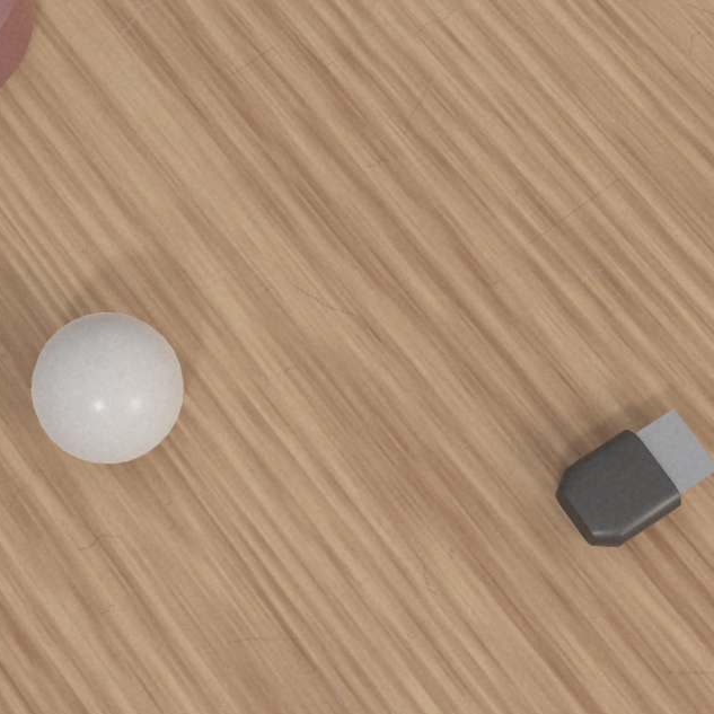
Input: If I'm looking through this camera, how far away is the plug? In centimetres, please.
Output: The depth of the plug is 41.1 cm.
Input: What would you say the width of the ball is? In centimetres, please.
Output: The ball measures 4.1 cm across.
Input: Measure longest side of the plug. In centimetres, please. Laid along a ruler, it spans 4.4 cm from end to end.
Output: The true length of the plug, not its pixel size, is 4.4 cm.
